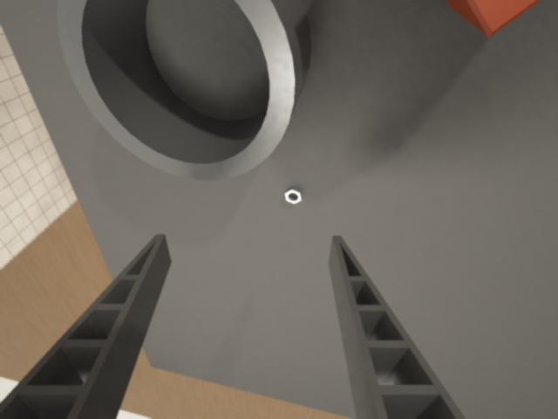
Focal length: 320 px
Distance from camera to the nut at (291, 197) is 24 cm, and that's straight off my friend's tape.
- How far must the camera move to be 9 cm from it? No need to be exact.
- That comes to 15 cm.
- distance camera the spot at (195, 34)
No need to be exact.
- It's 18 cm away.
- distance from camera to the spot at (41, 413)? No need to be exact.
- 10 cm.
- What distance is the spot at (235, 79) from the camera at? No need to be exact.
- 19 cm from the camera.
